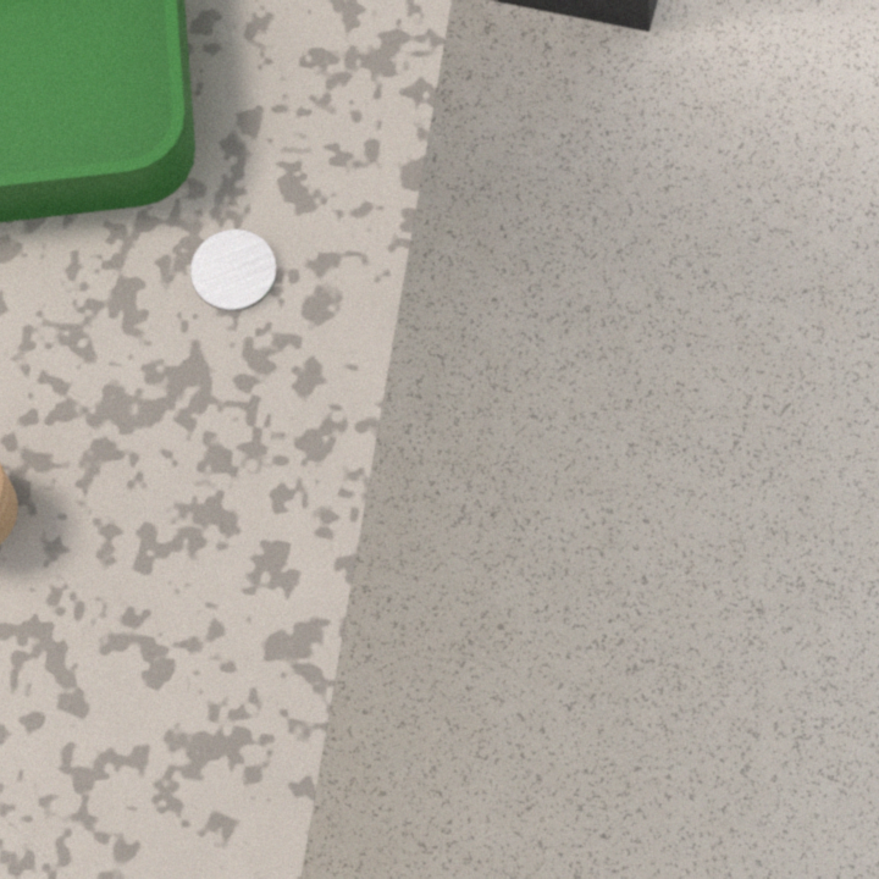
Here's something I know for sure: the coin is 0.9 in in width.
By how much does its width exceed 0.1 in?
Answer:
Going by the figure you gave, it's 0.8 in.
